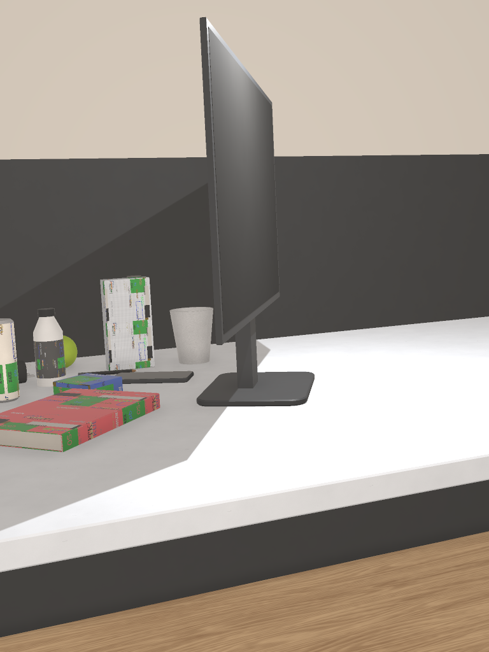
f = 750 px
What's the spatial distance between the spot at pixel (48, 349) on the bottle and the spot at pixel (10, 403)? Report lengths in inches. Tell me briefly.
6 inches or so.

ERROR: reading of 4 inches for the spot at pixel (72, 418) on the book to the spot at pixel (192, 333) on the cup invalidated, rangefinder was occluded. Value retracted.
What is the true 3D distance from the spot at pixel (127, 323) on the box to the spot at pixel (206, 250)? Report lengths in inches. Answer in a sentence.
I'd say 19 inches.

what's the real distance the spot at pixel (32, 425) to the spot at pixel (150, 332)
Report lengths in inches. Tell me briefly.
21 inches or so.

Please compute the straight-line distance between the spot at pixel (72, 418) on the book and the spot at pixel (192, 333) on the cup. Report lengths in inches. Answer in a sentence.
My estimate is 20 inches.

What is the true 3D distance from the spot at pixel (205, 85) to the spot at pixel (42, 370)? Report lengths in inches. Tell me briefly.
Close to 26 inches.

